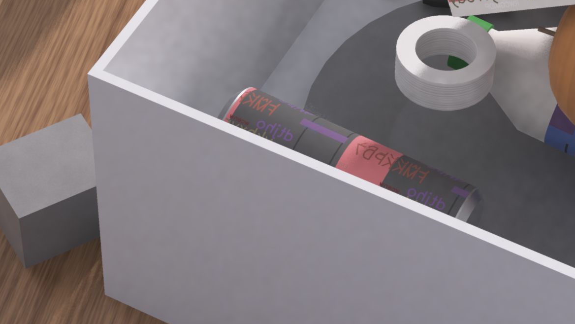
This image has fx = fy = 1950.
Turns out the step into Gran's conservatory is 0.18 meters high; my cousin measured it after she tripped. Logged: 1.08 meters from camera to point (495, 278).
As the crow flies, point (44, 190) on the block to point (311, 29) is 0.27 meters.
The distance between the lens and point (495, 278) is 1.08 meters.
